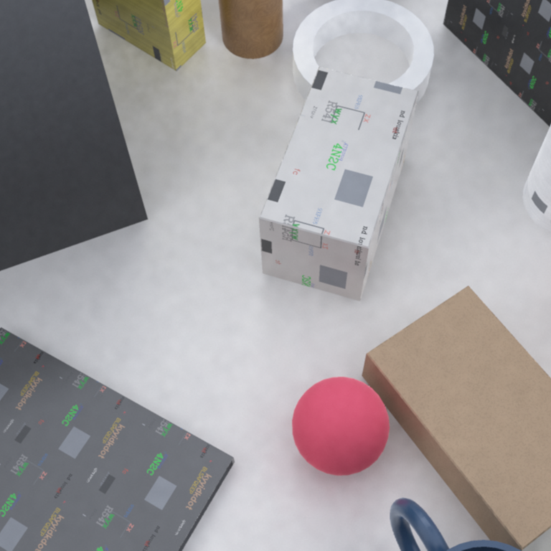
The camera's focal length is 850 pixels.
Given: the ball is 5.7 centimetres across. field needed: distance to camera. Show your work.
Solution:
True size ≈ 5.7 cm (as stated)
Opposite edges: (292, 426), (389, 426)
Apparent size = 389 − 292 = 97 px
Depth = focal length × true size / apparent size = 850 × 5.7 / 97 = 49.9 cm
